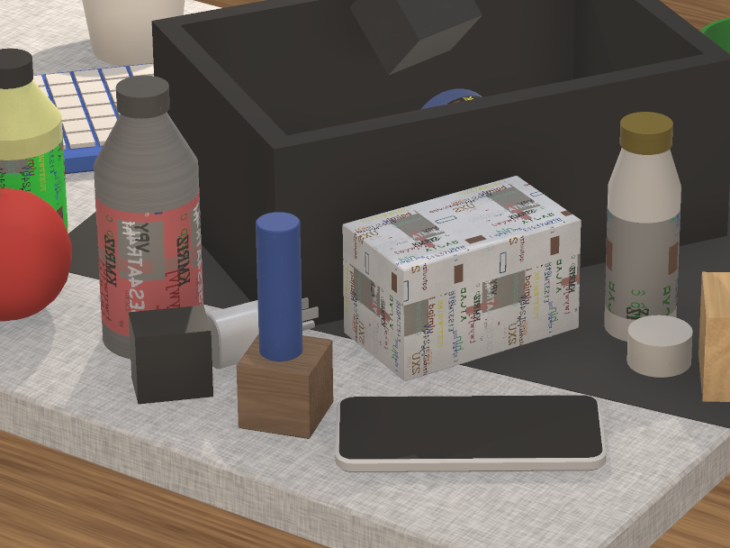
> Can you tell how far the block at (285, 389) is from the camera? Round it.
About 1.9 m
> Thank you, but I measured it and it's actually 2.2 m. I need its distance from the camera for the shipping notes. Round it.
2.2 m
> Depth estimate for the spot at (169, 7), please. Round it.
About 2.7 m
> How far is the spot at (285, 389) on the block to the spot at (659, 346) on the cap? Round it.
About 0.3 m
